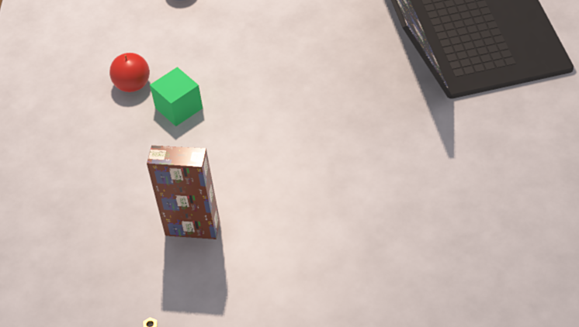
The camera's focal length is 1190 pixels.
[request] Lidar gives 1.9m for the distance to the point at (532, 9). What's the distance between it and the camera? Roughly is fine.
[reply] 1.9m
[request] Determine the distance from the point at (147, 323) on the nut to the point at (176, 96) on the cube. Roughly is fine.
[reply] 0.4m
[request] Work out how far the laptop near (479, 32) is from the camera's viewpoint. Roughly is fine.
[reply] 1.9m
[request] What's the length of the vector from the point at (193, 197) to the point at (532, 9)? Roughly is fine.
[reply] 0.7m
